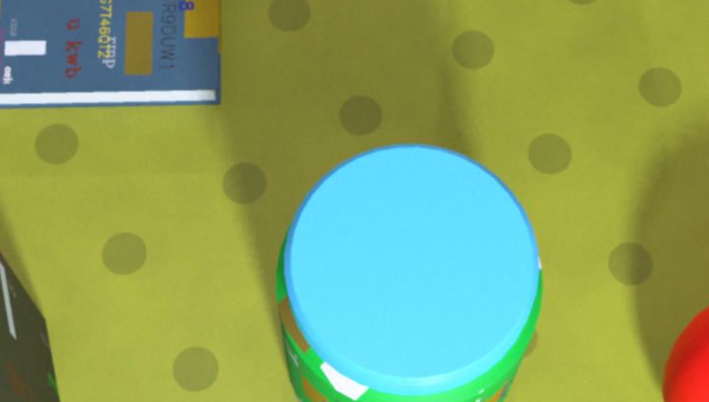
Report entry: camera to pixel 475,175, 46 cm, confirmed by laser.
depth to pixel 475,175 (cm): 46
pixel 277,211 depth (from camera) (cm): 57.1
